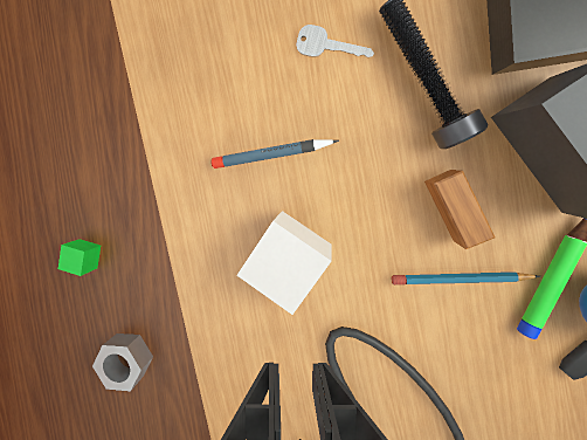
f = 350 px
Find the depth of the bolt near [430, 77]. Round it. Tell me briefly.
Looks like 22 cm.
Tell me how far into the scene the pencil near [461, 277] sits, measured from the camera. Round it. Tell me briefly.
That's 26 cm.
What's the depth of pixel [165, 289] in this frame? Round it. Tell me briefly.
29 cm from the camera.
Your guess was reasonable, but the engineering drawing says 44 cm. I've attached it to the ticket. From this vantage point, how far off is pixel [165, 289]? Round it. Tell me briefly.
44 cm from the camera.
